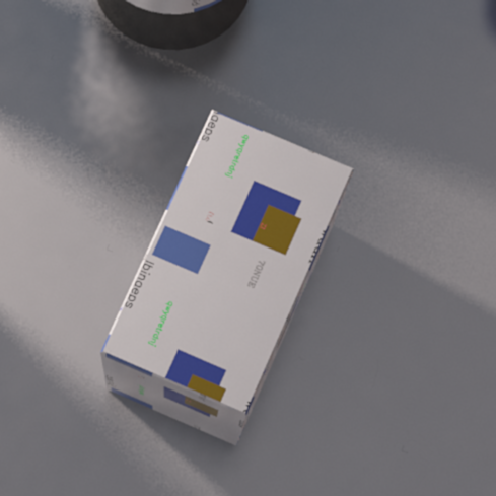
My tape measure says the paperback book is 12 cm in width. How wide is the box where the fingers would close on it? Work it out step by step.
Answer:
Distance ≈ 63.0 cm
Endpoints: (150, 244), (296, 308)
Apparent size = sqrt((296 - 150)^2 + (308 - 244)^2) = 159 px
Focal length ≈ 1570 px
Actual size = distance * apparent size / focal length = 63.0 * 159 / 1570 = 6.4 cm
